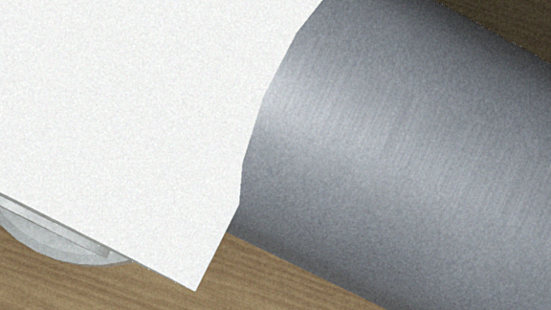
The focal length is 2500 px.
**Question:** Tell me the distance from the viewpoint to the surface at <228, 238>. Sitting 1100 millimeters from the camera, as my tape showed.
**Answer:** Depth: 1100 millimeters.

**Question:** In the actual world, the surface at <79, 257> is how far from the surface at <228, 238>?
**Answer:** Straight line: 71 millimeters.

